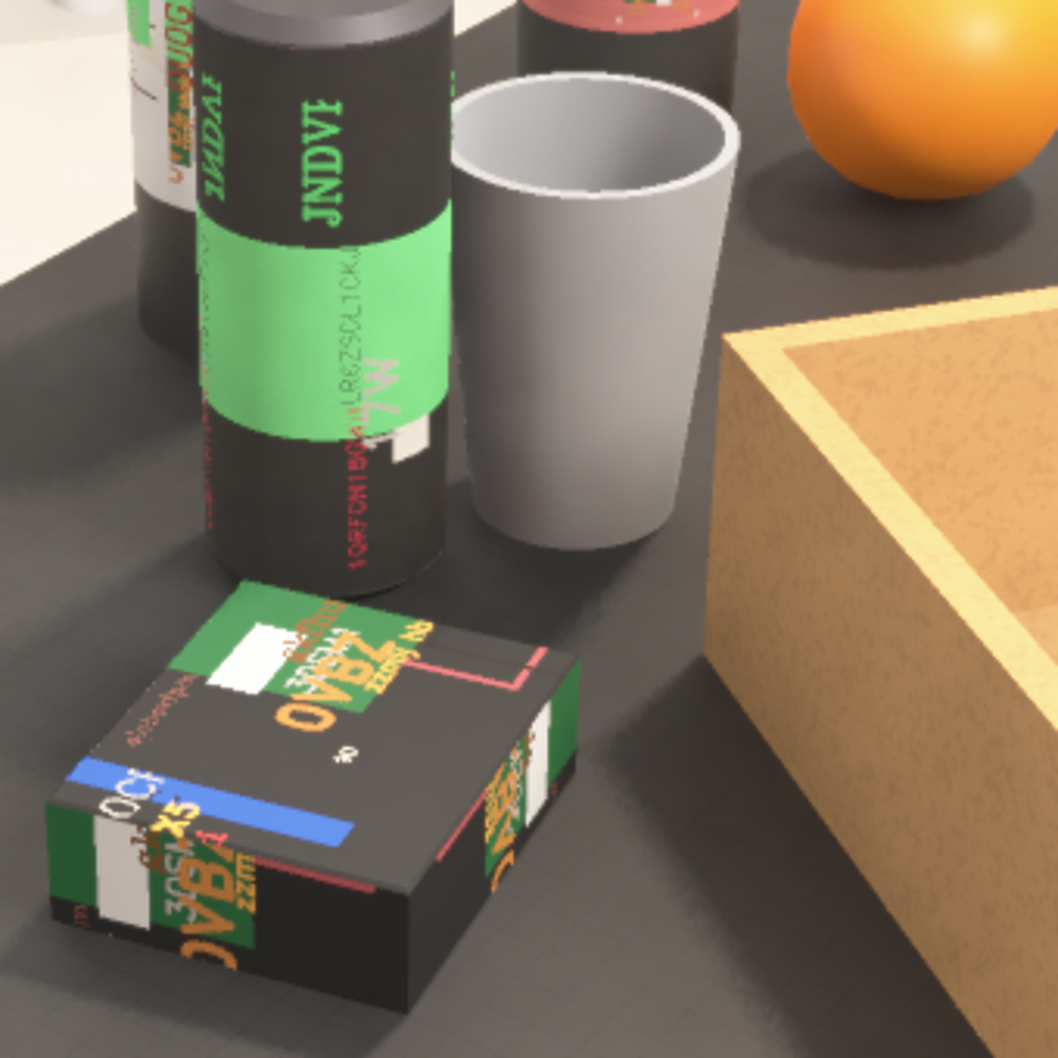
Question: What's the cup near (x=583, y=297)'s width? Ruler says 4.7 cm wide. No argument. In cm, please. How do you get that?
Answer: Real span = 4.7 cm, as given
So the width is 4.7 cm.
